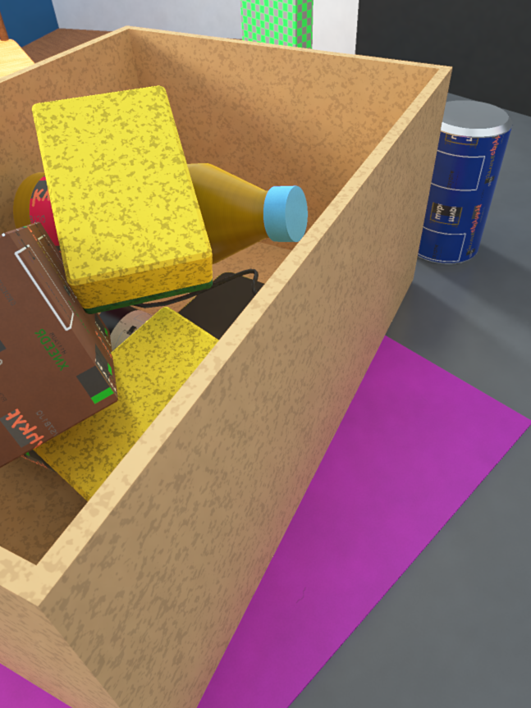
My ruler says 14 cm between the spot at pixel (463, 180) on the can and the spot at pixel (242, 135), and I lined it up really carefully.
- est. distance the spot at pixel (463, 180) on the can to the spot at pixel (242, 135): 14 cm
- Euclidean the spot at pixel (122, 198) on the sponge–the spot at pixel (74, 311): 4.4 cm
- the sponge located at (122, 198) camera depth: 19.7 cm
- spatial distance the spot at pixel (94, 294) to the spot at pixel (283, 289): 7.8 cm
